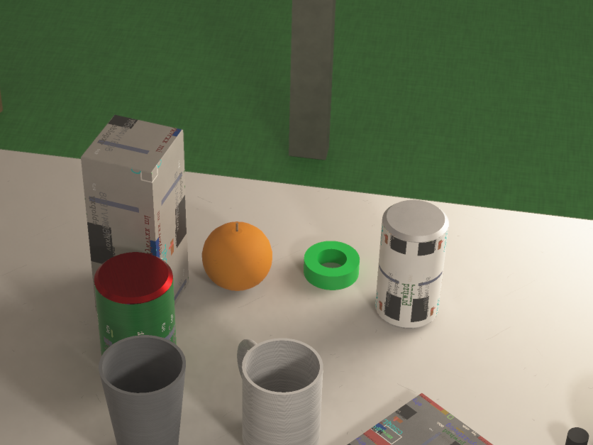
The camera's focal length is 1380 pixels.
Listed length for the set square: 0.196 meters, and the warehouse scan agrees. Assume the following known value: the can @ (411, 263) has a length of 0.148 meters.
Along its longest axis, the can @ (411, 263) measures 0.148 meters.
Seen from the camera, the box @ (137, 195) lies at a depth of 1.462 meters.
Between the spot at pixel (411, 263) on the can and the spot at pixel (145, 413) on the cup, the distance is 0.358 meters.
